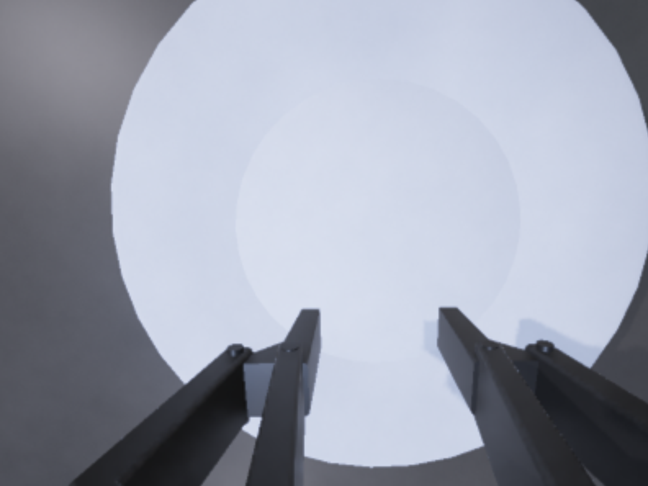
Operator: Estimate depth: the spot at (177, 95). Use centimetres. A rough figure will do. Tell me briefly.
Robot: Roughly 18 cm.
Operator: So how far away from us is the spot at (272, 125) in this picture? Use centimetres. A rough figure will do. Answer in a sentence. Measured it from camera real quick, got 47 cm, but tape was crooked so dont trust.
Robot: The depth is 20 cm.
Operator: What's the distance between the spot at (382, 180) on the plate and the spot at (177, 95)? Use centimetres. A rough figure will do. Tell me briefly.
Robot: 10 cm
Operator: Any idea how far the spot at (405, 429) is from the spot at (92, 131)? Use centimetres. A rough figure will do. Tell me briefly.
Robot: Just about 23 cm.
